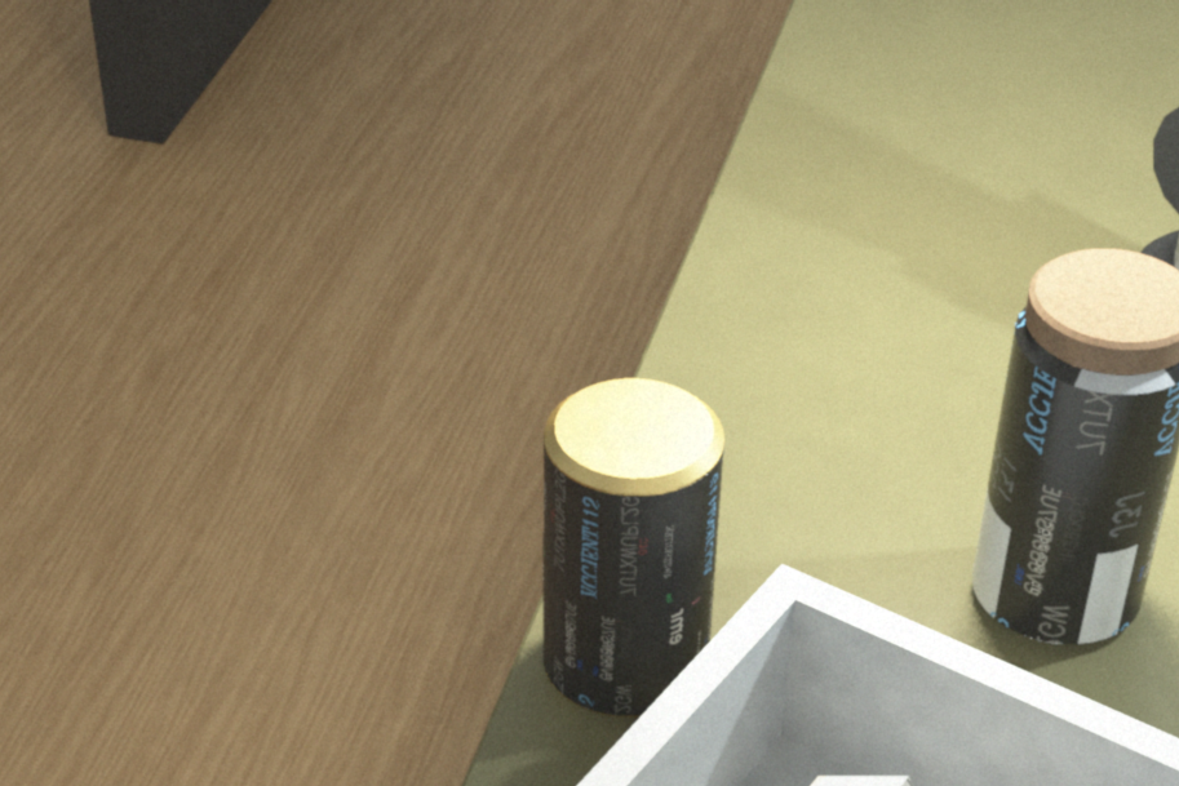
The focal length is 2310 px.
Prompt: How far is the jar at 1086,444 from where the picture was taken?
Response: Around 85.7cm.

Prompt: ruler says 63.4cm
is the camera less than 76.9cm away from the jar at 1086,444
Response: Yep.

